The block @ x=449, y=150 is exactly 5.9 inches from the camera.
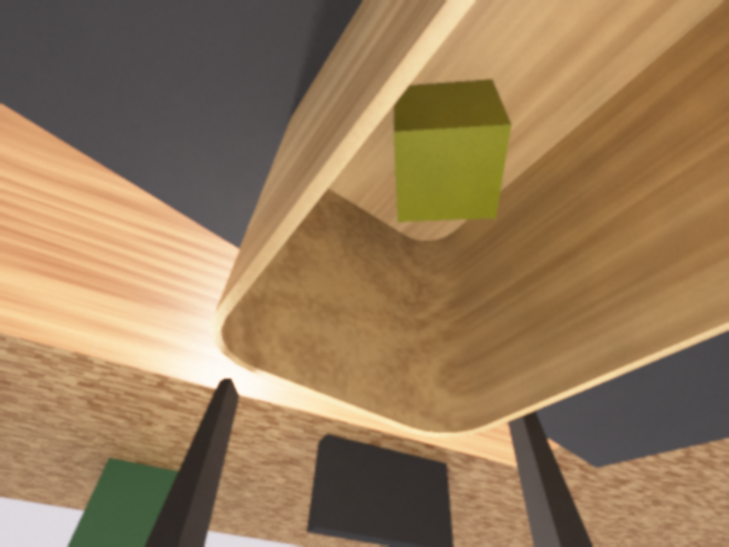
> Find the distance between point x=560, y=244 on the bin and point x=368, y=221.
approx. 3.7 inches
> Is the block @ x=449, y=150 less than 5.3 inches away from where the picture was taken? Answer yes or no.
no
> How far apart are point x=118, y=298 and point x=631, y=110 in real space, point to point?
approx. 12.8 inches
